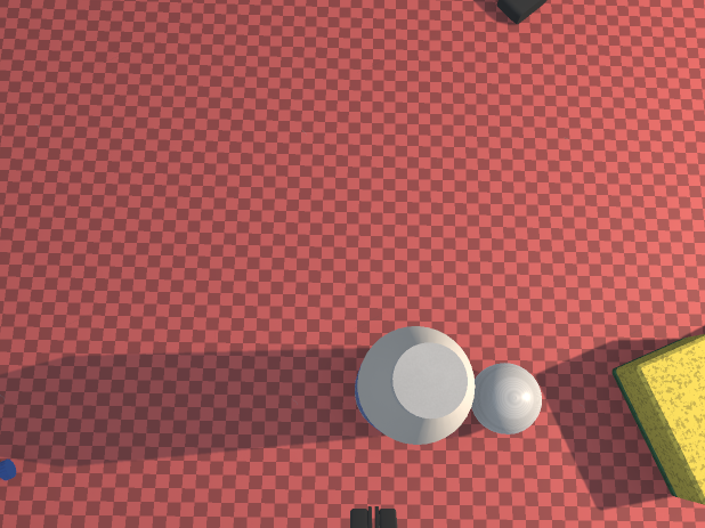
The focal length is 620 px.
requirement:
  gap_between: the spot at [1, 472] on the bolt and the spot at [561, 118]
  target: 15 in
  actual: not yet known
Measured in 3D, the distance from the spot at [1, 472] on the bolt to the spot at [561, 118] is 17 in.
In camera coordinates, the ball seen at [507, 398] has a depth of 14 in.
